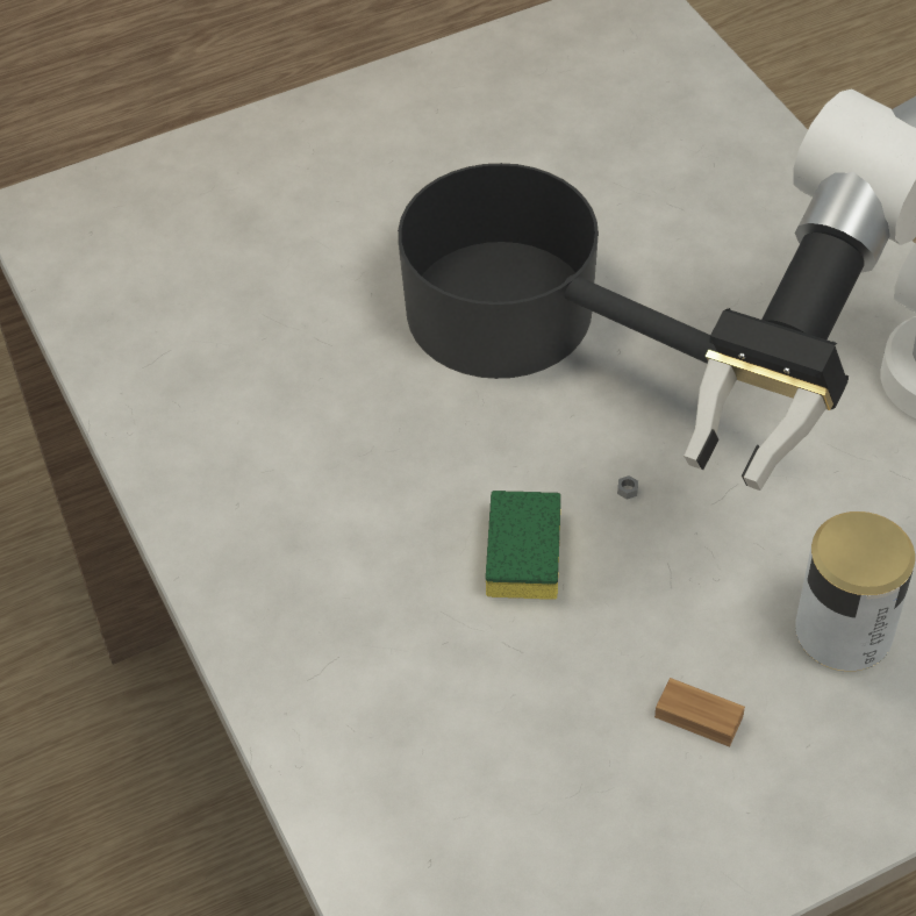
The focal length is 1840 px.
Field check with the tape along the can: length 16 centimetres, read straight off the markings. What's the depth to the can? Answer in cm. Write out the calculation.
Real span: about 16.0 cm (given)
Endpoints: (834, 669), (872, 514)
Span in pixels = sqrt((872 - 834)^2 + (669 - 514)^2) = 160 px
Depth = focal length * real span / span in pixels = 1840 * 16.0 / 160 = 184.0 cm
